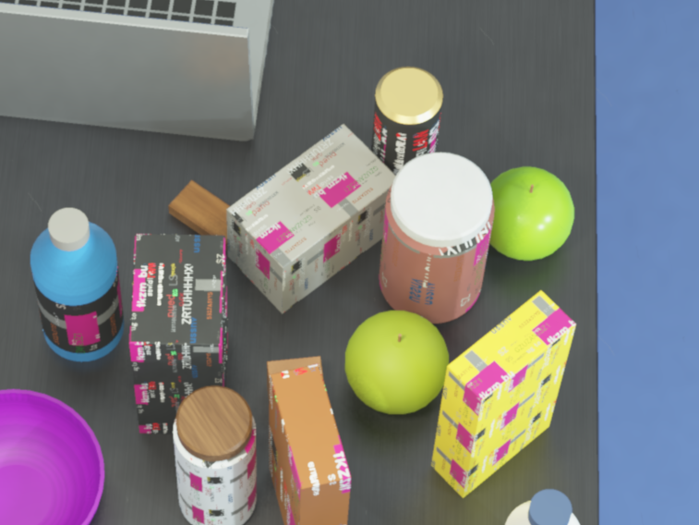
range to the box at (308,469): 1.66 m
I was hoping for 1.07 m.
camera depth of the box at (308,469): 1.66 m
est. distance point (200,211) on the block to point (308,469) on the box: 0.35 m
